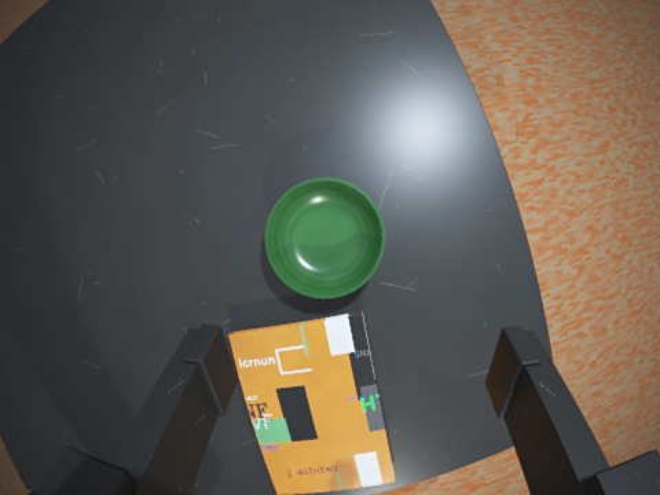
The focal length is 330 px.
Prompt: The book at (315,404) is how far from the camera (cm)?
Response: 28.1 cm

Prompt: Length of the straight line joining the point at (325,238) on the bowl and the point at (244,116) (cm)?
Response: 15 cm

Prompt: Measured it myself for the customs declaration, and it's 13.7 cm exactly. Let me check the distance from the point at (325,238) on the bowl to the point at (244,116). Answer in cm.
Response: 13.7 cm

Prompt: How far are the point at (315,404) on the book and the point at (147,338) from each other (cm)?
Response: 17.2 cm

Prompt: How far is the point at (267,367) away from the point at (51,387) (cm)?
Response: 31.6 cm

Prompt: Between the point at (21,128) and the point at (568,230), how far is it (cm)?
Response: 124.1 cm

